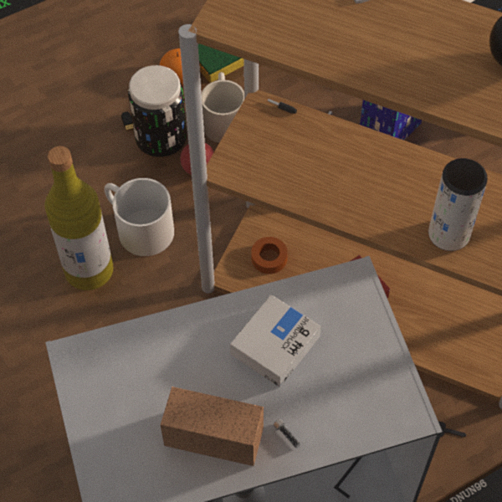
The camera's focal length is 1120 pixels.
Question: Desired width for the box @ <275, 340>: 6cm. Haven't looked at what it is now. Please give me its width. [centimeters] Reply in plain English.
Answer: I'd put it at 8cm.

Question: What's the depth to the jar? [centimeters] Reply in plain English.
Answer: The jar sits about 175cm away.

